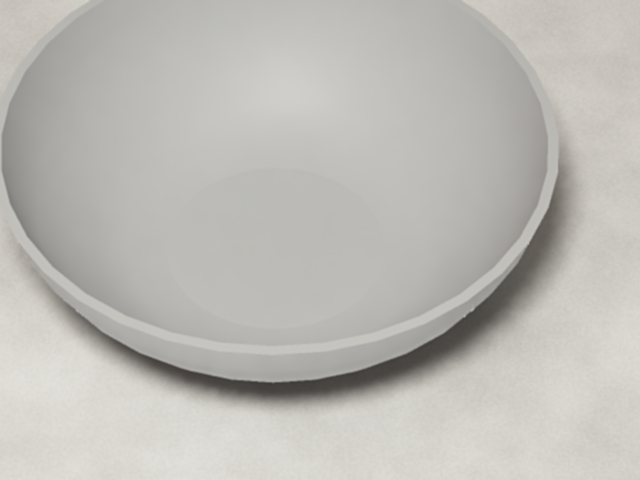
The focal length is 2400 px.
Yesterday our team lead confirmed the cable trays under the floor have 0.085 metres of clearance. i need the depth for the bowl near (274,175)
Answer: roughly 0.739 metres
